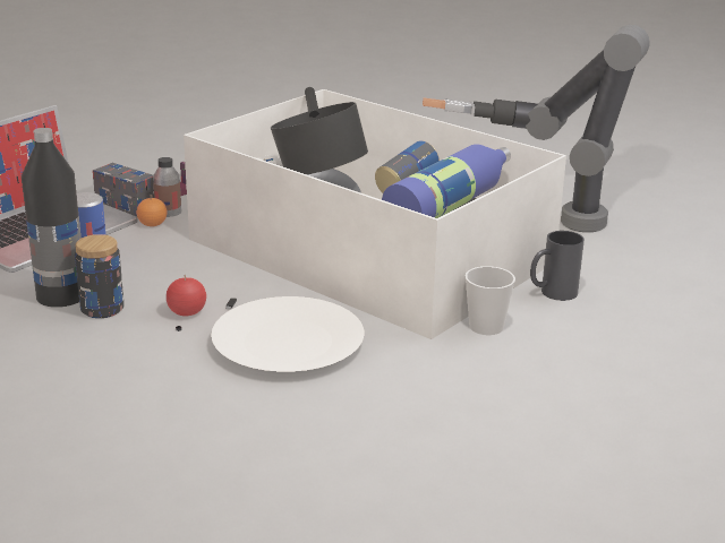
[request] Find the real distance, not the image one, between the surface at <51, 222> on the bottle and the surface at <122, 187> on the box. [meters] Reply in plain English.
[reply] It's about 0.43 m.
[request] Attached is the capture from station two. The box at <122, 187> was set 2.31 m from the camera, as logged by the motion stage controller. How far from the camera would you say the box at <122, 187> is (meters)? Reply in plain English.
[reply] It's 2.31 m, as stated.
